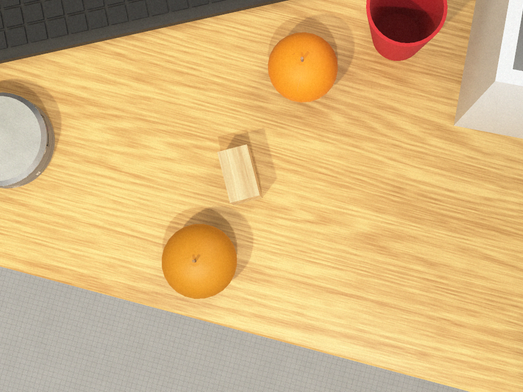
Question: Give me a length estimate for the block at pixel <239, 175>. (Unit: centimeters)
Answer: ~5 cm

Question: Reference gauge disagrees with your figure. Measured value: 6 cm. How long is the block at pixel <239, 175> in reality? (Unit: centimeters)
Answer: 6 cm

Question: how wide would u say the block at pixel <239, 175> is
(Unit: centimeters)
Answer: ~4 cm

